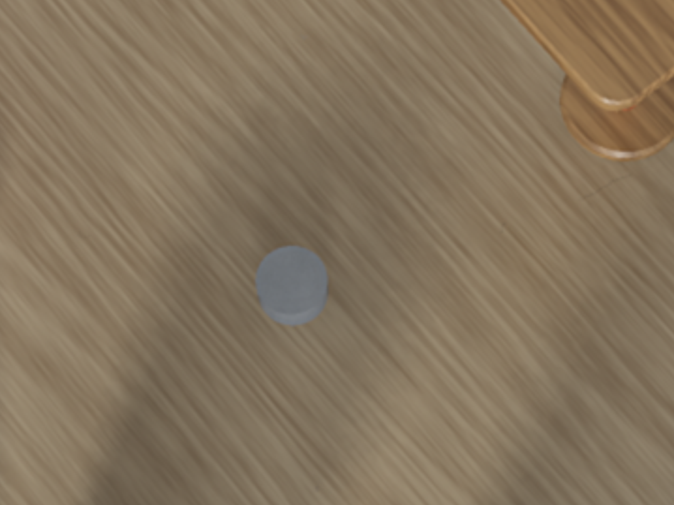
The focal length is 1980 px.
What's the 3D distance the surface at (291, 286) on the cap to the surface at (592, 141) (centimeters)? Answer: About 14.9 cm.
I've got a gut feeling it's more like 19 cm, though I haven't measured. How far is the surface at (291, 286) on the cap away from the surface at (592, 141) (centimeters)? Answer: About 14.9 cm.
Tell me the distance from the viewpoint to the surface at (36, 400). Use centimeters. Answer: About 85 cm.
